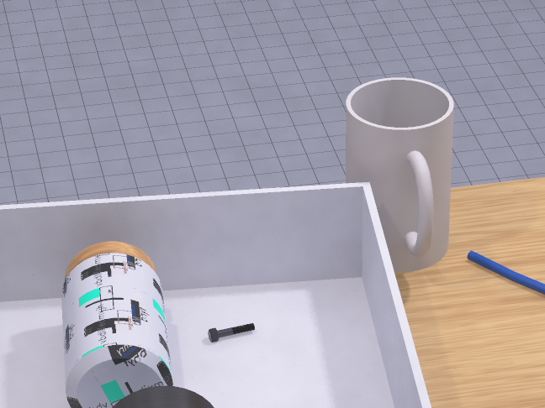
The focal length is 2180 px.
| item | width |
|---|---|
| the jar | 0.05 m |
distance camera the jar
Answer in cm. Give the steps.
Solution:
Actual span ≈ 5.0 cm (given)
Edges: (63, 339), (166, 327)
Span in pixels = √((166 - 63)² + (339 - 327)²) = 104 px
Depth = focal length · actual span / span in pixels = 2180 · 5.0 / 104 = 104.8 cm
